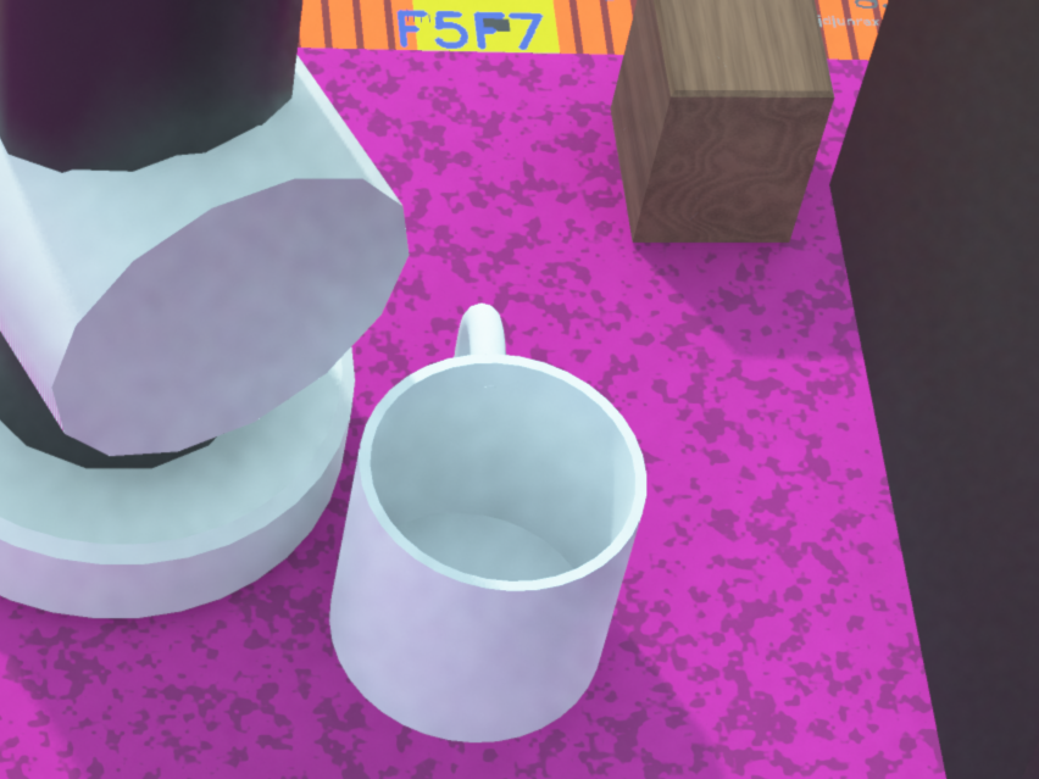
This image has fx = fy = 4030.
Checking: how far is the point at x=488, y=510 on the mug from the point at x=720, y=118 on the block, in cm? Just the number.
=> 13.8
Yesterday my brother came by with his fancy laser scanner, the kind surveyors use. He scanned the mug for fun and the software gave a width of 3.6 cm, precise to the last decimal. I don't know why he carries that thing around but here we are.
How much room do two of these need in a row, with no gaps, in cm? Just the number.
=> 7.2
